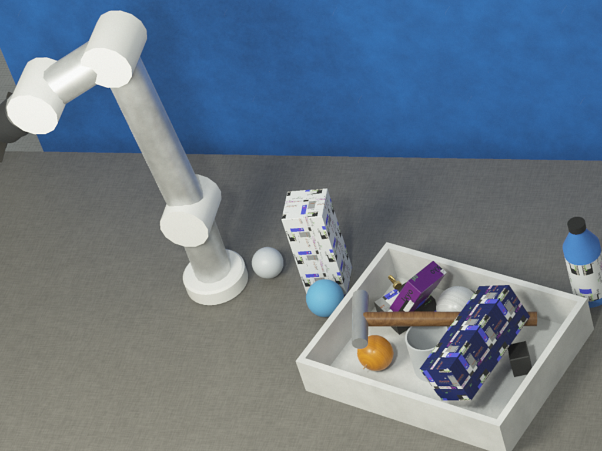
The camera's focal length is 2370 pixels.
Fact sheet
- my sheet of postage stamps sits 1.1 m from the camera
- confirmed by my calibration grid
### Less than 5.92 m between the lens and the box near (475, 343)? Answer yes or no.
Yes.

